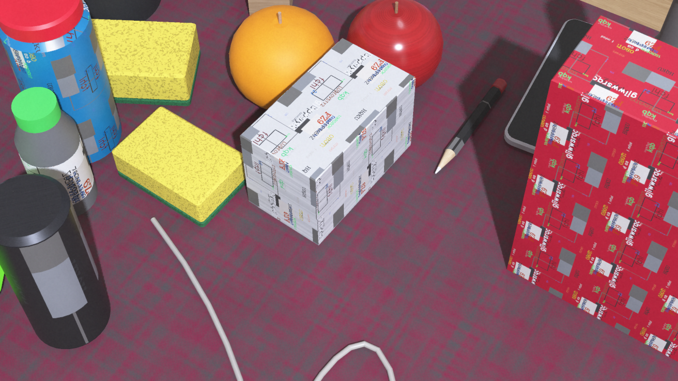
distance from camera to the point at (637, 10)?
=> 2.174m.
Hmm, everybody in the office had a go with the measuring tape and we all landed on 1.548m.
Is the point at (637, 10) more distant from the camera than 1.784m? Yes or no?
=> No.
